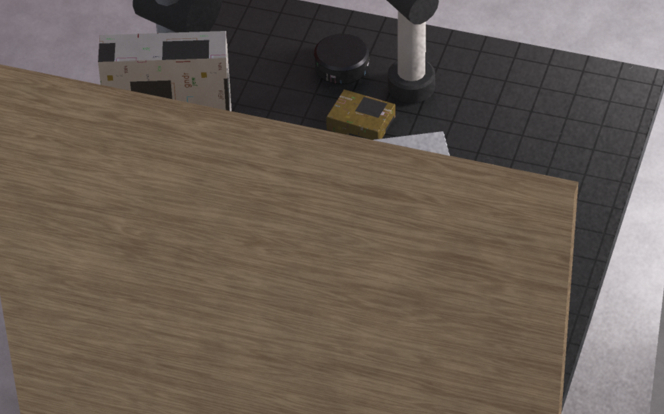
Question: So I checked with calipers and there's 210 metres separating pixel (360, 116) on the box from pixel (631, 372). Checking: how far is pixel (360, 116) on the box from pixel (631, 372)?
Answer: 210 metres can't be right. It looks like about 0.79 metres.

